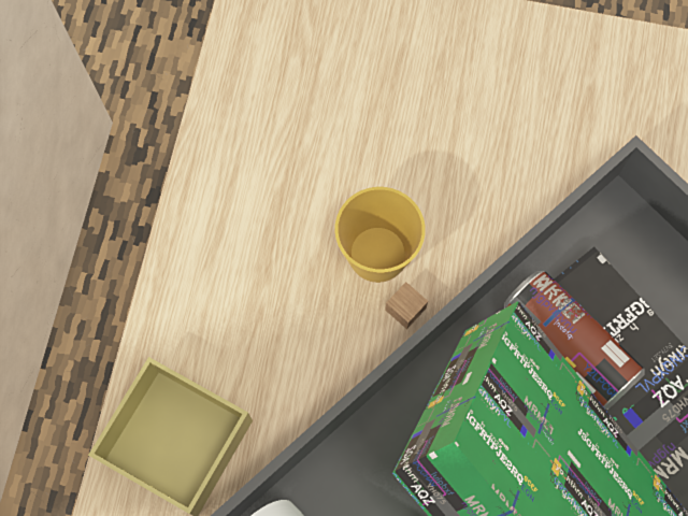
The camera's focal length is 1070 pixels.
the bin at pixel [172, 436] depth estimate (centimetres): 102
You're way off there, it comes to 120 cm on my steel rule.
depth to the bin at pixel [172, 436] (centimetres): 120
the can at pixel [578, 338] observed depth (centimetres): 113
